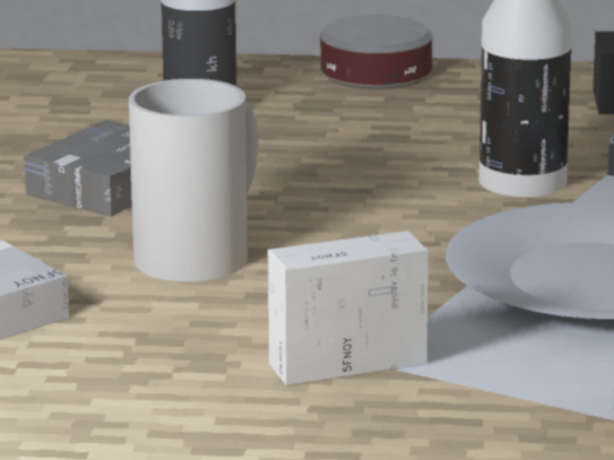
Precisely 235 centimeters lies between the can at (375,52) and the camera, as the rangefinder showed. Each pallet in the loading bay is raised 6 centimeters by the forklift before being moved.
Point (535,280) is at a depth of 193 centimeters.
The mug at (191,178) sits 191 centimeters from the camera.
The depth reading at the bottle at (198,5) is 223 centimeters.
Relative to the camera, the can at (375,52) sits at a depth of 235 centimeters.
